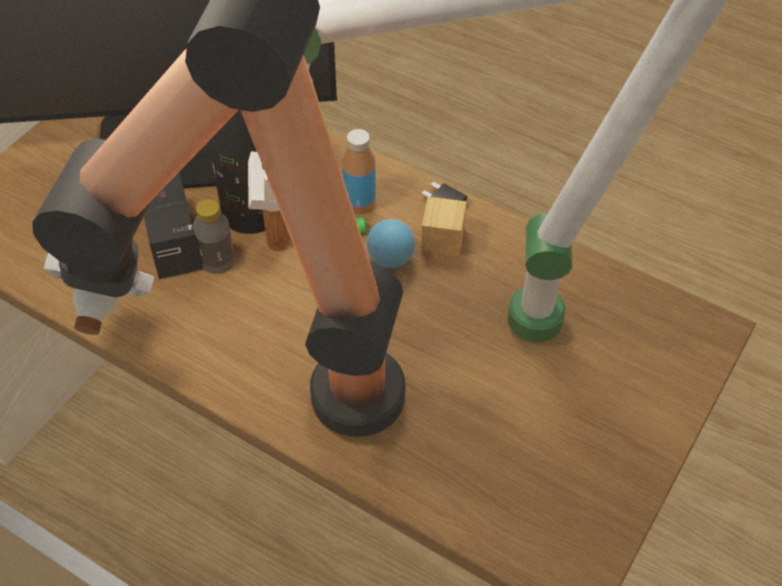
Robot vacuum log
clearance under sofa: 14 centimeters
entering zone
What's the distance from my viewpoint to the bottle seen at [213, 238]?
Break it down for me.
Physical size ≈ 4.6 cm
Opposite edges: (195, 239), (230, 233)
Size in pixels = √((230 − 195)² + (239 − 233)²) = 36 px
Focal length ≈ 1070 px
Depth = focal length × physical size ÷ size in pixels = 1070 × 4.6 ÷ 36 = 136.7 cm
